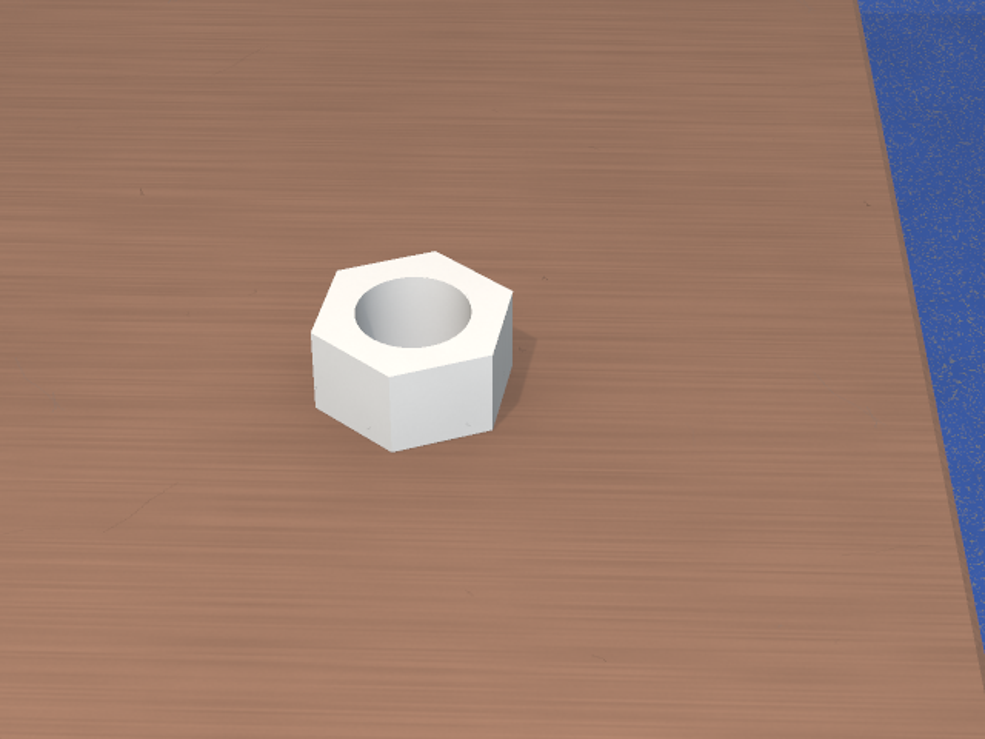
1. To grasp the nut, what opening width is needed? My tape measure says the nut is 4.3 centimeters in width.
4.3 centimeters
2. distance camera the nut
46.5 centimeters
